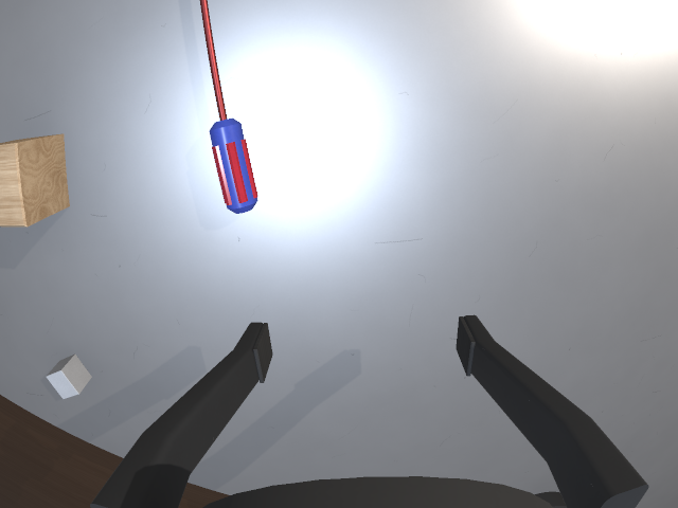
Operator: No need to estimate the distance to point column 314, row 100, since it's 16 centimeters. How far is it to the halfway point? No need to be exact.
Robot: 8 centimeters.
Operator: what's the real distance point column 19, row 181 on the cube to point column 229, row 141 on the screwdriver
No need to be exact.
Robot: 10 centimeters.
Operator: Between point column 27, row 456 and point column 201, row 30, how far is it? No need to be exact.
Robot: 258 centimeters.
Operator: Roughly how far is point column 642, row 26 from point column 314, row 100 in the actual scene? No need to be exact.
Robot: 18 centimeters.
